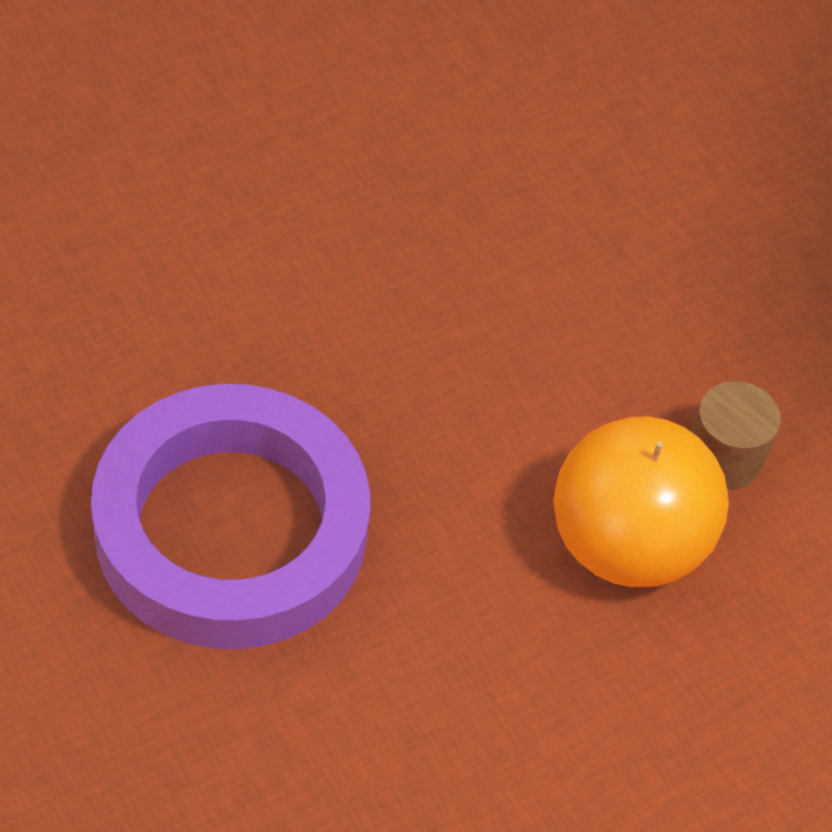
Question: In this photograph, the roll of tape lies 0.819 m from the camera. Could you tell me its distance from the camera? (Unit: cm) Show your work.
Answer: Distance from the camera = 81.9 cm, as given
No estimate is needed, so the answer is 81.9 cm.
